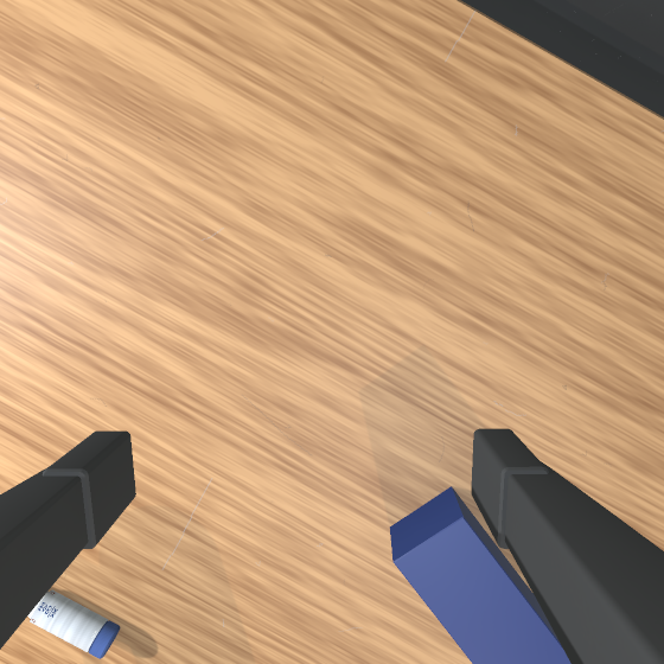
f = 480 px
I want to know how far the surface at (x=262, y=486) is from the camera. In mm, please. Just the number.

281

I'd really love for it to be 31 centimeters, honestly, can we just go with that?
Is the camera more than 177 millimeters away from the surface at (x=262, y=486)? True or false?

true

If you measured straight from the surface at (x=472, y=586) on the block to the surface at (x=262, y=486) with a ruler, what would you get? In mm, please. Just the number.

124

